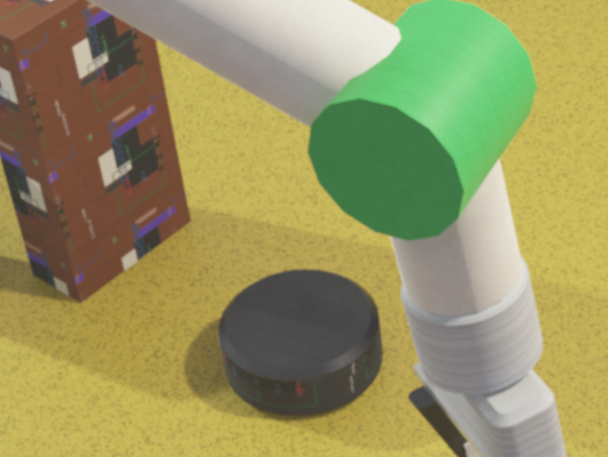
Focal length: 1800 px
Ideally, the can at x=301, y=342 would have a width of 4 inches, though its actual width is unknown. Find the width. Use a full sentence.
Width-wise, the can at x=301, y=342 comes in at 3 inches.

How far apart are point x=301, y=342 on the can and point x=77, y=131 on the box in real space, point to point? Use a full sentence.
The direct distance between point x=301, y=342 on the can and point x=77, y=131 on the box works out to 6 inches.

